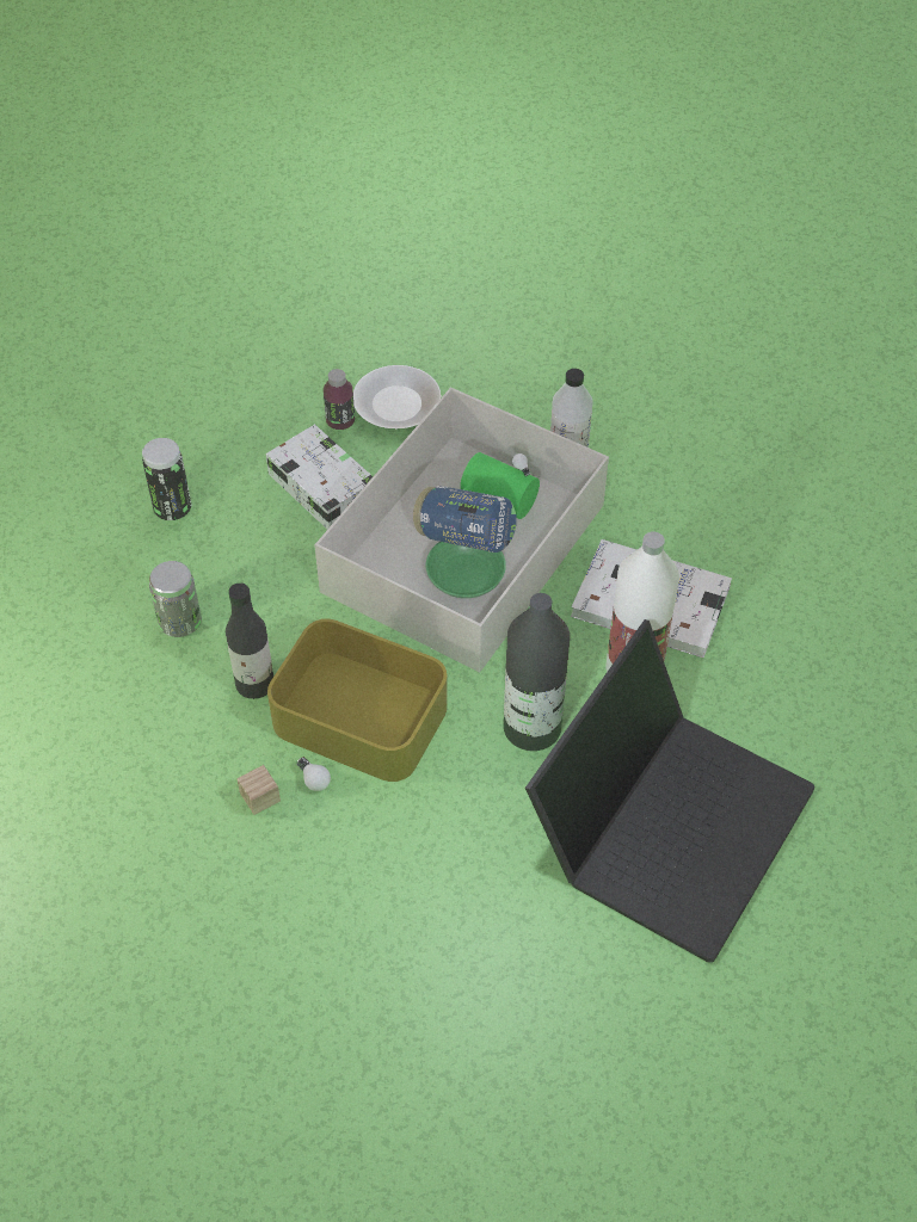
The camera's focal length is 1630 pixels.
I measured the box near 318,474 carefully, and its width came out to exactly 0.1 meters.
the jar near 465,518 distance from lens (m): 2.2
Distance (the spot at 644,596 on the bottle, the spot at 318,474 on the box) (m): 0.6
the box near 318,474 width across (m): 0.1
